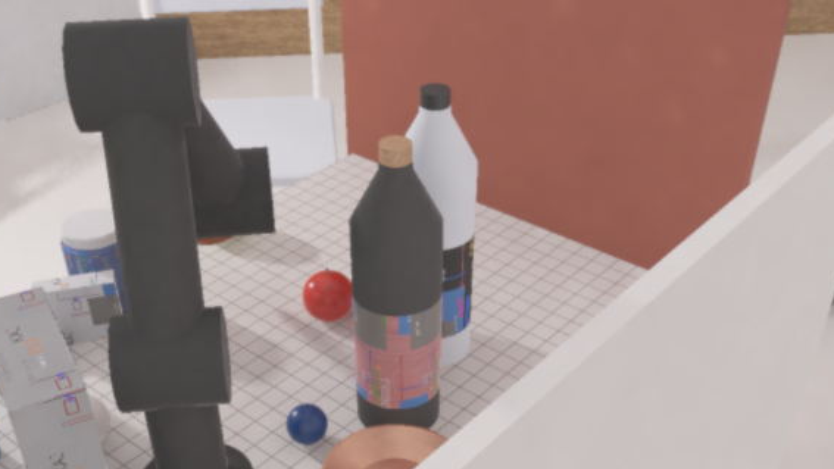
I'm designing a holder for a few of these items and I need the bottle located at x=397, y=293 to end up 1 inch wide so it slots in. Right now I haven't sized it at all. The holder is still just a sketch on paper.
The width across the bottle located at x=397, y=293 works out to 3 inches.
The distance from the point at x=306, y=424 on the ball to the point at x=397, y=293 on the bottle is 7 inches.
